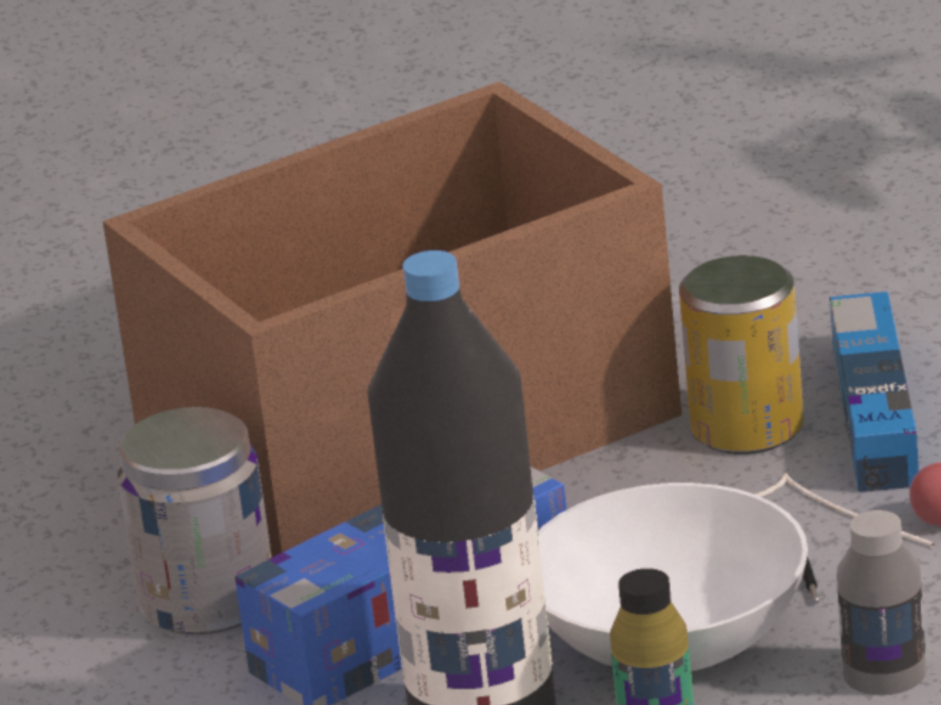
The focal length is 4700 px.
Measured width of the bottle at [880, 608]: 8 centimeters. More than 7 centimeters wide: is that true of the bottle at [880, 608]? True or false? true
